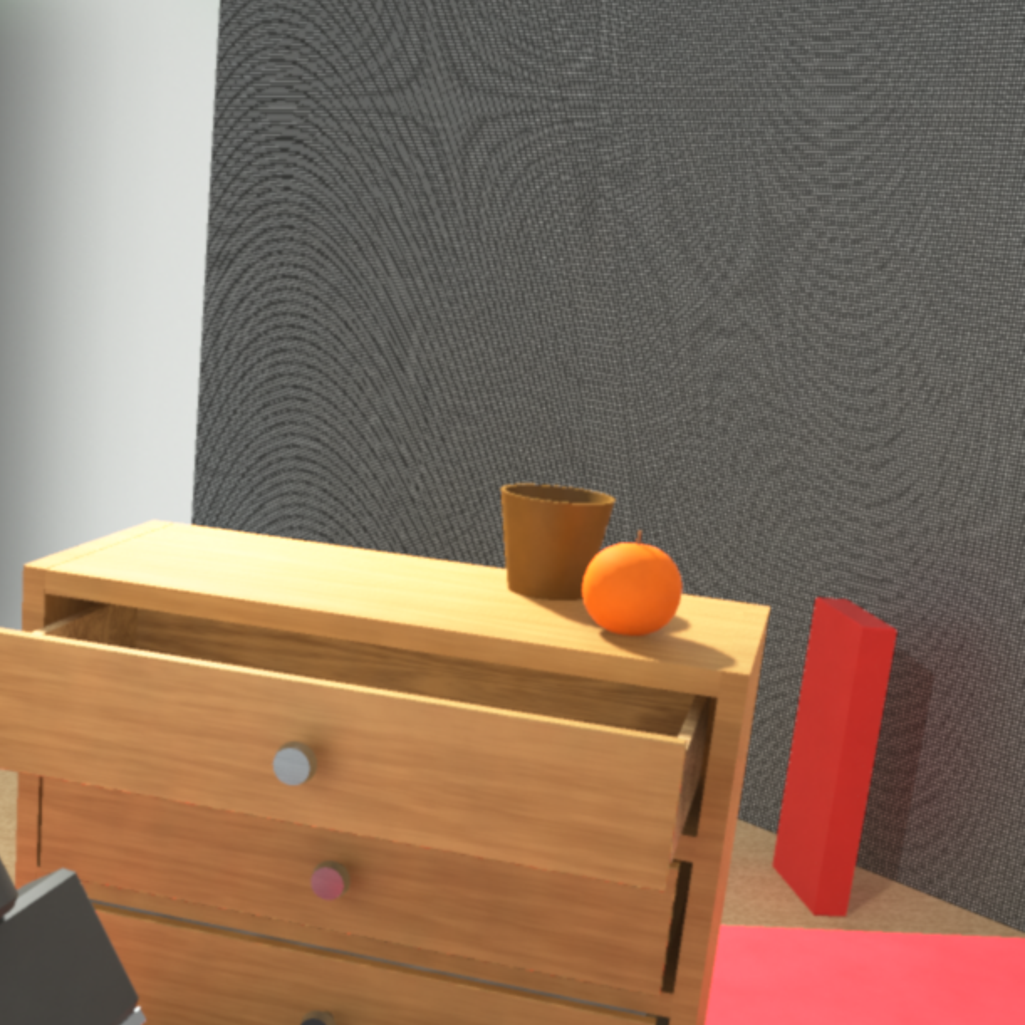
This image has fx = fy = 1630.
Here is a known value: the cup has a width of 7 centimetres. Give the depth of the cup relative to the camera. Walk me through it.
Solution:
True size ~ 7.0 cm, as given
Endpoints: (505, 542), (601, 542)
Size in the image = 601 - 505 = 96 px
Depth = focal length * true size / size in the image = 1630 * 7.0 / 96 = 118.9 cm
